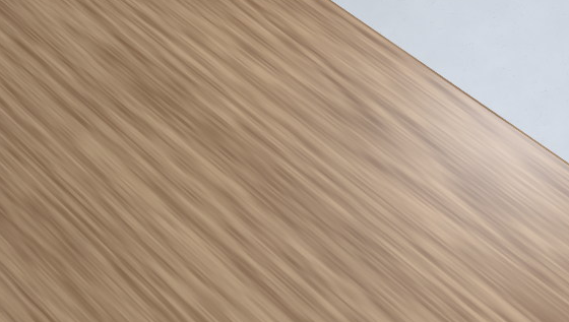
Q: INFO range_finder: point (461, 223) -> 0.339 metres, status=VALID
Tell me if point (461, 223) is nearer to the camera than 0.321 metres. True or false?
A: False
